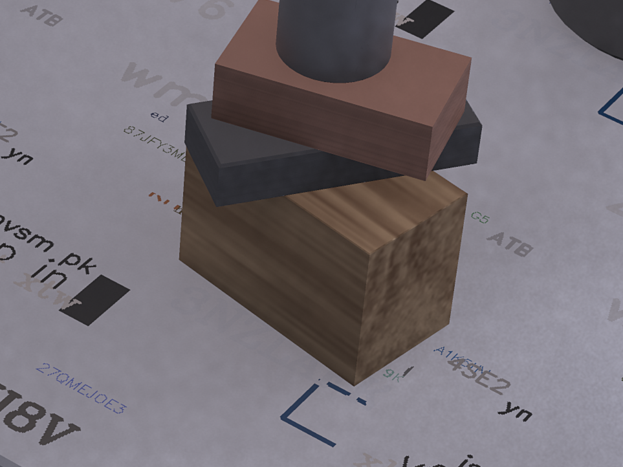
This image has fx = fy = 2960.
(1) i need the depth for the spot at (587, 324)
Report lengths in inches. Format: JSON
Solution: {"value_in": 37.9}
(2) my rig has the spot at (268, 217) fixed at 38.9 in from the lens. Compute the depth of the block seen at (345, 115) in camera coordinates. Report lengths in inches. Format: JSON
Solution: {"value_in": 37.6}
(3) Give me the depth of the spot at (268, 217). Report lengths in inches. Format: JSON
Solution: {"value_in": 38.9}
